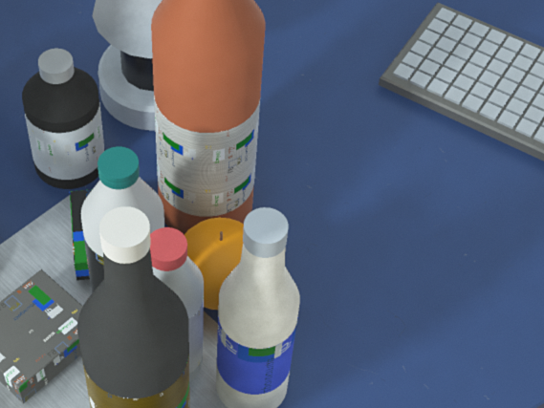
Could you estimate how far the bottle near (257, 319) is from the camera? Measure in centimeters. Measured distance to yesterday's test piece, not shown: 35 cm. 80.8 cm
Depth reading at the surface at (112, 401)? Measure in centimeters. 77.5 cm
